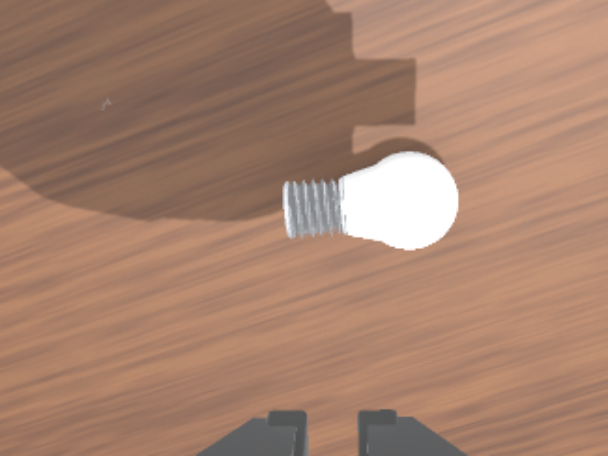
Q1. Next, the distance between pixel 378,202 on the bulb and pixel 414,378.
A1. Roughly 3.2 inches.

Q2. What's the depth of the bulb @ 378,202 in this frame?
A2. Roughly 9.2 inches.

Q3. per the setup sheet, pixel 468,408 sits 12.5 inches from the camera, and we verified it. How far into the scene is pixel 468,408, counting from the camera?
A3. 12.5 inches.

